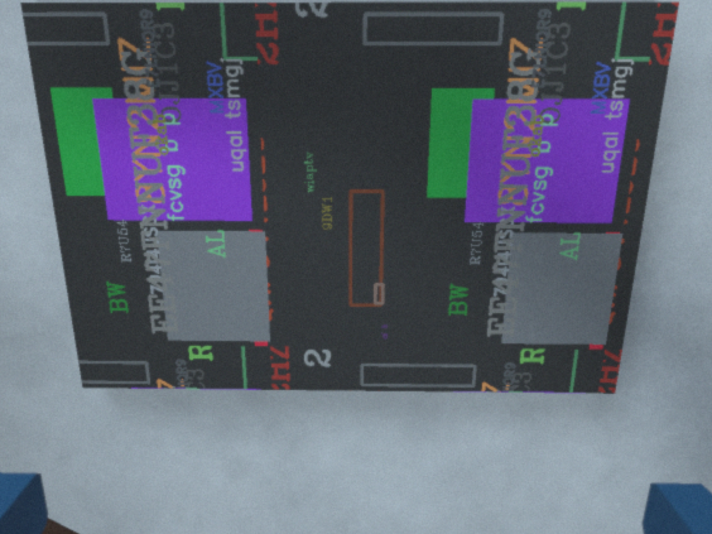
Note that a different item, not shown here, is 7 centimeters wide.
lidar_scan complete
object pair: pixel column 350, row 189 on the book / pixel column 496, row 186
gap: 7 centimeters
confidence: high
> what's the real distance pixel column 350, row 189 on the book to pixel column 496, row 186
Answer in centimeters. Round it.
7
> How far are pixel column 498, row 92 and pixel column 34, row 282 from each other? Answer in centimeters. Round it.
26
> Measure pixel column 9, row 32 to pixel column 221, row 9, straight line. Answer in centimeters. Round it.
11
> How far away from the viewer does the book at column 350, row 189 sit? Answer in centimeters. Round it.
32
